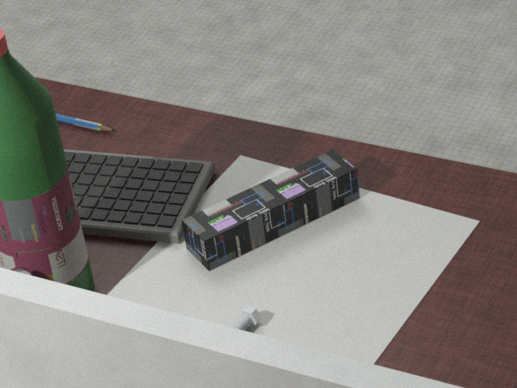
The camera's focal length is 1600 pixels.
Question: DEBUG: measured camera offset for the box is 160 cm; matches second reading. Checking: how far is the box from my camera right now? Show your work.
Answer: Depth = 160.0 cm (as stated)
No estimate is needed, so the answer is 160.0 cm.
